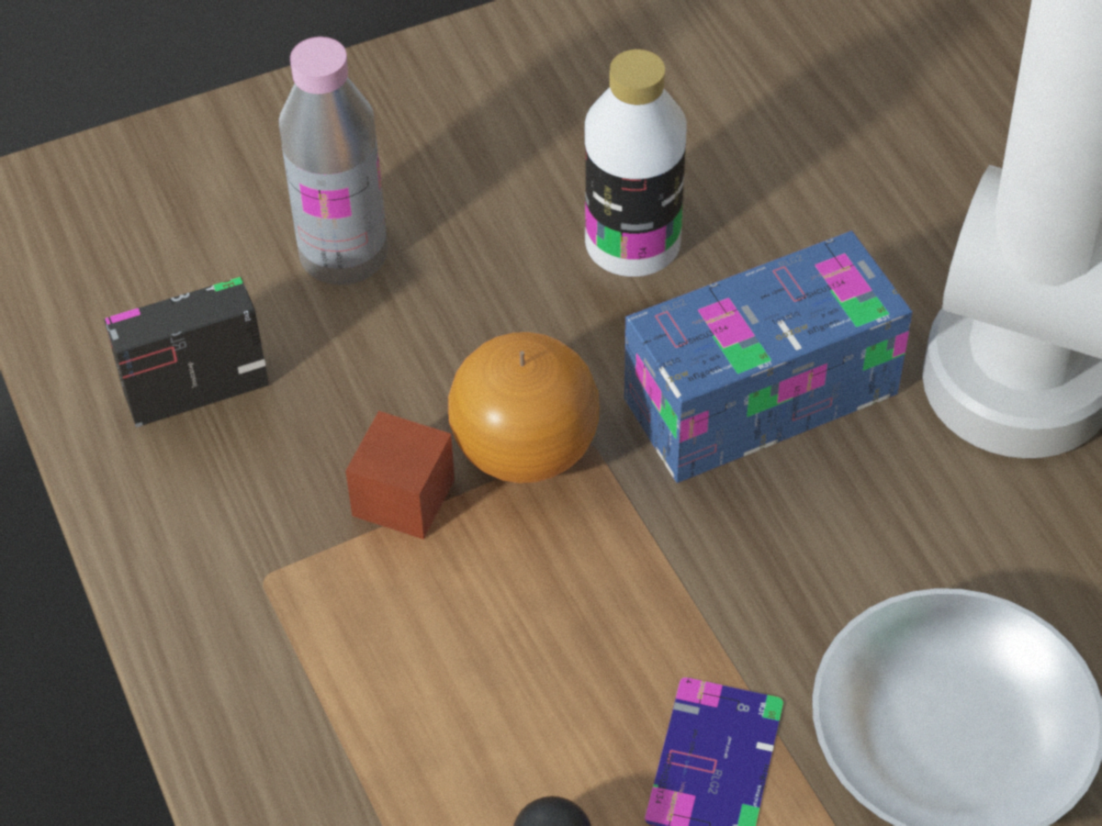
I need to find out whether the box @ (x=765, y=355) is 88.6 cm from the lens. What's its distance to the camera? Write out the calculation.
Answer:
Physical span ≈ 16.2 cm
Edges: (630, 408), (903, 299)
Span in the image = sqrt((903 - 630)^2 + (408 - 299)^2) = 294 px
Focal length ≈ 2290 px
Depth = focal length * physical span / span in the image = 2290 * 16.2 / 294 = 126.2 cm
